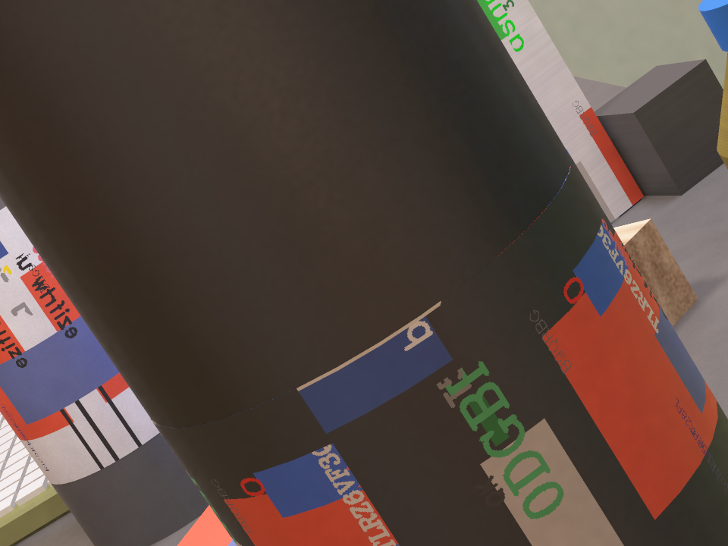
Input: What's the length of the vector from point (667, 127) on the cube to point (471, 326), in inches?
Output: 21.1 in.
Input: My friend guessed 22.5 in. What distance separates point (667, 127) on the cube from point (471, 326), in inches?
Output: 21.1 in.
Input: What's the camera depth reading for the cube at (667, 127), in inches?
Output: 32.2 in.
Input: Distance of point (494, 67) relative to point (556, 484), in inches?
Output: 2.7 in.
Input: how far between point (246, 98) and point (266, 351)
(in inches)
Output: 1.6 in.
